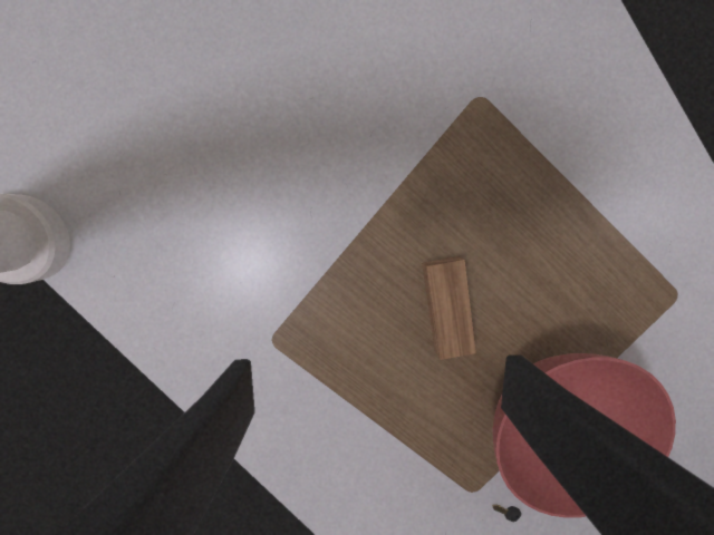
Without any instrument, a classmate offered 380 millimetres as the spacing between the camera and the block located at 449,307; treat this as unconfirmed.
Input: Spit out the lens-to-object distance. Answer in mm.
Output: About 329 millimetres.
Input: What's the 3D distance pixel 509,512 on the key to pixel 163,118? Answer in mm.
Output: Roughly 610 millimetres in a straight line.
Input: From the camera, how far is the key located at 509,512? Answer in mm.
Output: Around 402 millimetres.
